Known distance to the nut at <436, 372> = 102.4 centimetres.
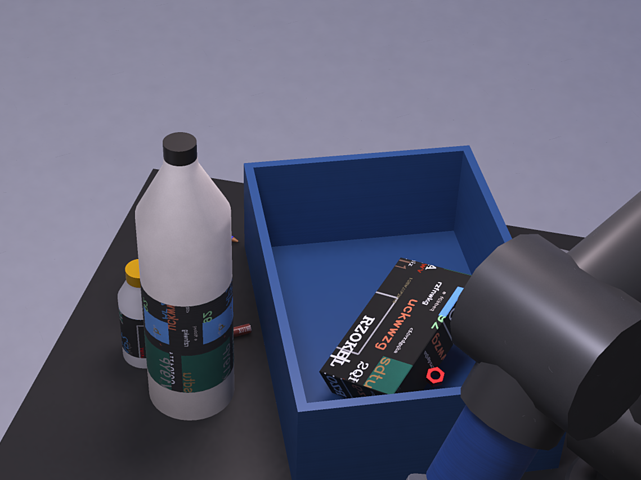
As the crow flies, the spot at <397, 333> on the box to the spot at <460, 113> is 128.5 centimetres.
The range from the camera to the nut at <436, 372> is 102.4 centimetres.
